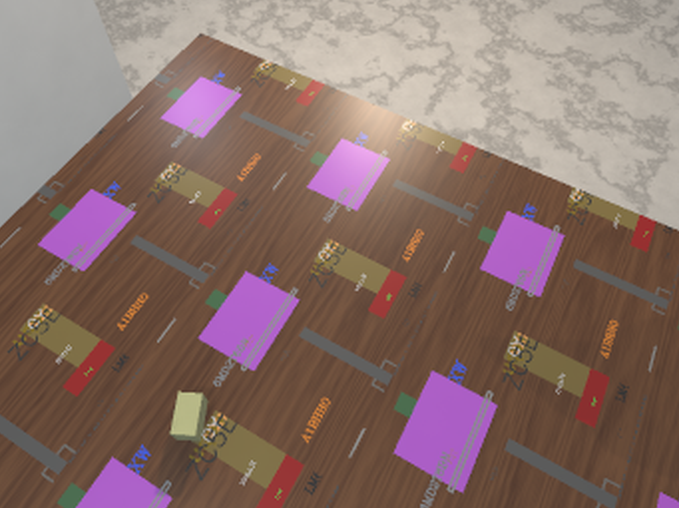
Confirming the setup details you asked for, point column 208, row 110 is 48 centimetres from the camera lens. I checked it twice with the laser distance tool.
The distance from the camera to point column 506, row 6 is 138 centimetres.
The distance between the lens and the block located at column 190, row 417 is 32 centimetres.
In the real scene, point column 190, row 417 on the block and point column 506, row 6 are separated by 140 centimetres, point to point.
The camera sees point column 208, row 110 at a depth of 48 centimetres.
